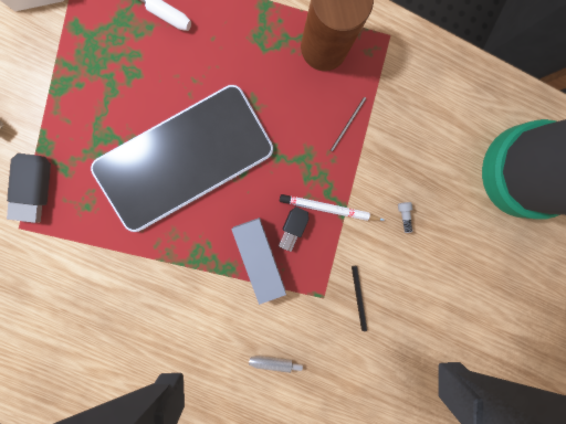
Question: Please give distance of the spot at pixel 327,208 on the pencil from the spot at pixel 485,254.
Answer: about 16.2 cm

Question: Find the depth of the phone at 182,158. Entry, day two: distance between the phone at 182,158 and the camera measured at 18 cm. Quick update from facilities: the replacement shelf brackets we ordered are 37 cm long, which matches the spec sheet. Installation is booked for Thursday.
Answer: 18 cm

